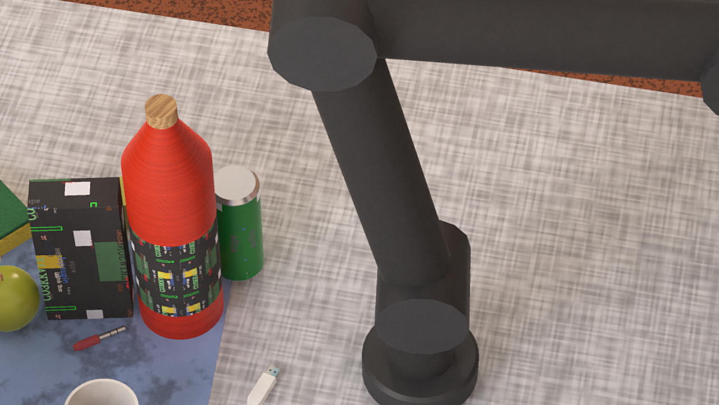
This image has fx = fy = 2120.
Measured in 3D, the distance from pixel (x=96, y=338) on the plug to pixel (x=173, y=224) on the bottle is 0.2 m.
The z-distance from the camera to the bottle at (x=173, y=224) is 2.04 m.
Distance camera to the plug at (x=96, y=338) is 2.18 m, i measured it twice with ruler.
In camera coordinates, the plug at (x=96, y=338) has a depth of 2.18 m.
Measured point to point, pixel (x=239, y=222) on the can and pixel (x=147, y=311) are 0.13 m apart.
